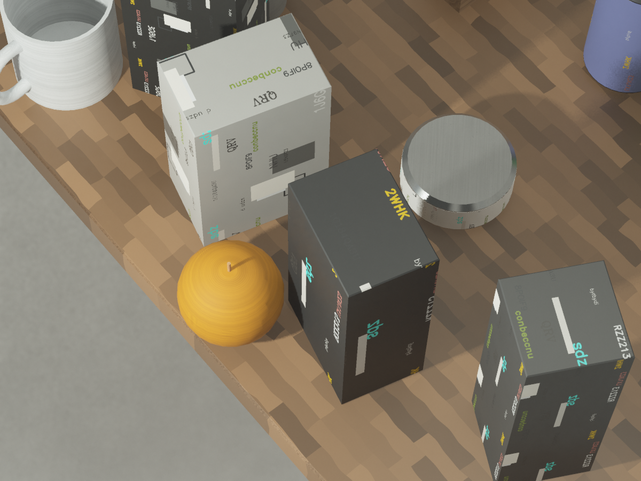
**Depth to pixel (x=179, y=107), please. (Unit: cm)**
around 121.2 centimeters

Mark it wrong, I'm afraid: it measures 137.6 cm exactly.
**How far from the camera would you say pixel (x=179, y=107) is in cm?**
137.6 centimeters

